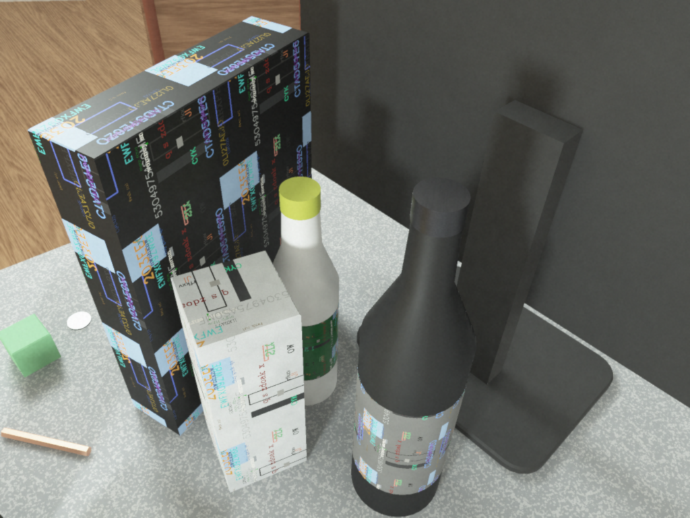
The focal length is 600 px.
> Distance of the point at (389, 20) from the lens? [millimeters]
about 484 mm
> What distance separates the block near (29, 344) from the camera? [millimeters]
about 564 mm
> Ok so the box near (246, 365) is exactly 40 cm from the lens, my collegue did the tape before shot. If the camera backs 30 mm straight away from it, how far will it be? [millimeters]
430 mm
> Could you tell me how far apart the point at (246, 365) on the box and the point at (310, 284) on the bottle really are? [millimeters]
about 90 mm
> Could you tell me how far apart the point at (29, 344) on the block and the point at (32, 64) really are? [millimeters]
about 2778 mm
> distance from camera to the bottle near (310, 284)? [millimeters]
about 463 mm
